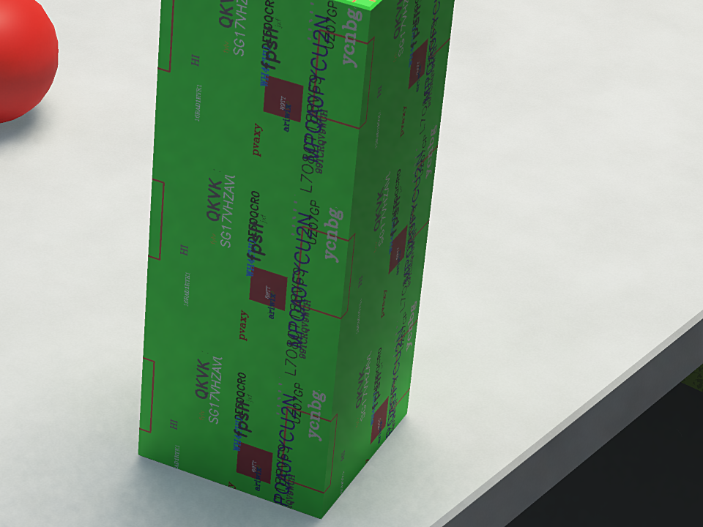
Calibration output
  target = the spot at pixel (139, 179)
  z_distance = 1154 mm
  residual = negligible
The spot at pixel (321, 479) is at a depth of 954 mm.
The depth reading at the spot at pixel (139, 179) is 1154 mm.
